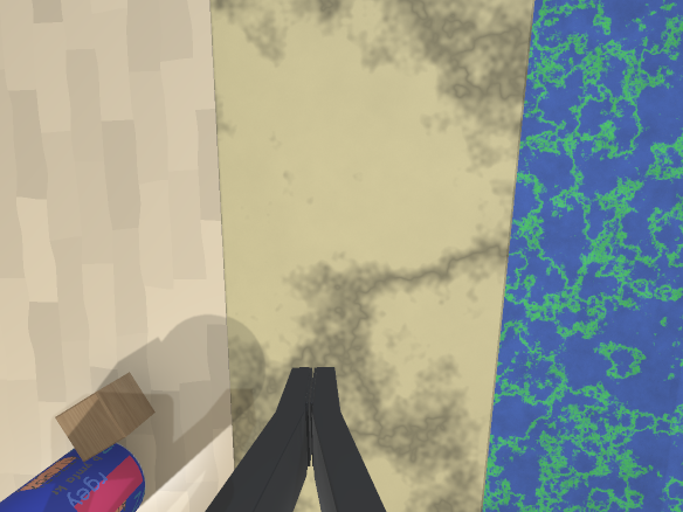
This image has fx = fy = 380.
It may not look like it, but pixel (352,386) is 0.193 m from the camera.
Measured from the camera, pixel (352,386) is 0.193 m away.
